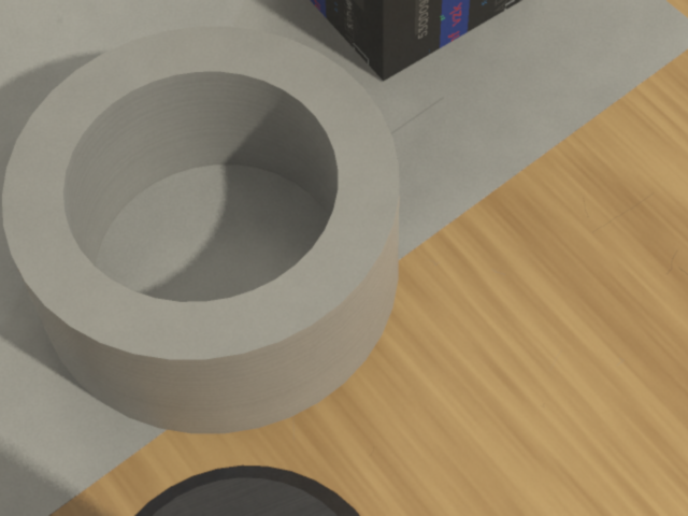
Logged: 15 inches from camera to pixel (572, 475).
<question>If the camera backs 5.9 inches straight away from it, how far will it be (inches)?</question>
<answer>20.9 inches</answer>
